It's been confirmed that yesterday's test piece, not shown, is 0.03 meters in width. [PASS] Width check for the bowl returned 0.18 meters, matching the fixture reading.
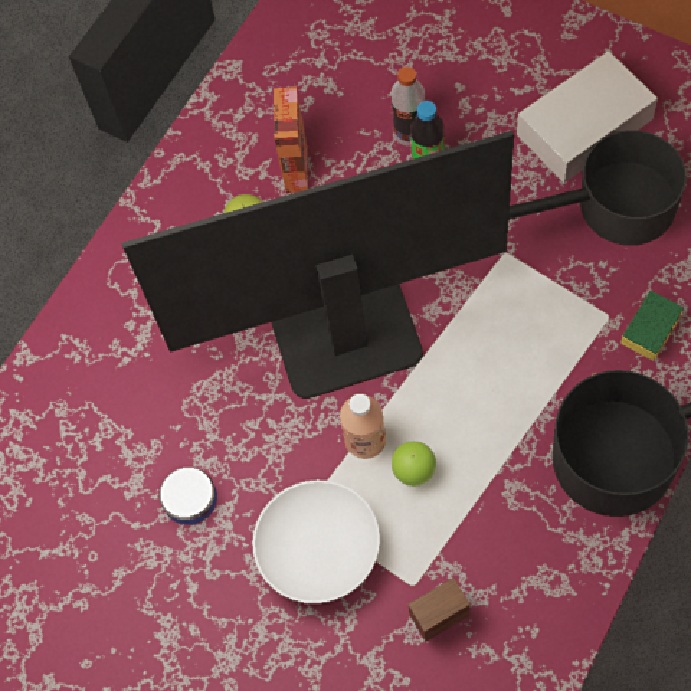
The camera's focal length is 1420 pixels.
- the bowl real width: 0.18 meters
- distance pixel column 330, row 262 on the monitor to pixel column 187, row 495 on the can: 0.42 meters
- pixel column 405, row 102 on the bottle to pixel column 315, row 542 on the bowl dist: 0.72 meters
